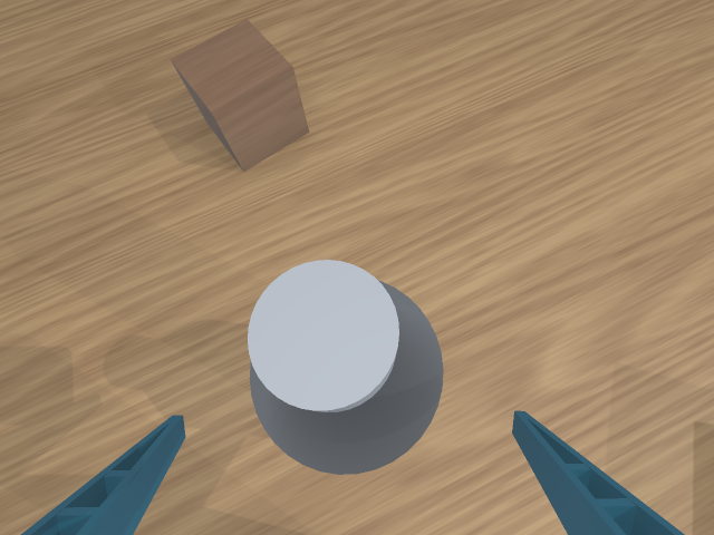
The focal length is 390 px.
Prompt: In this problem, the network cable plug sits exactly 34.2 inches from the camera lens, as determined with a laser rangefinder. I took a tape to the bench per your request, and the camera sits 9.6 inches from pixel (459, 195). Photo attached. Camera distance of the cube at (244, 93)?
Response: That's 8.5 inches.

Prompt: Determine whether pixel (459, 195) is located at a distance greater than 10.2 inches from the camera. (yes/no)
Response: No.

